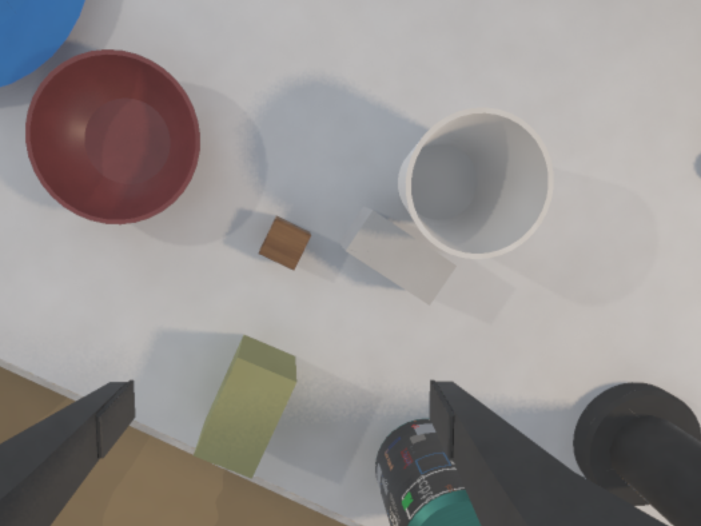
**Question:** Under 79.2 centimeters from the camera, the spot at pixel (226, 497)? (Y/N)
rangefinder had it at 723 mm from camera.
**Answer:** Y

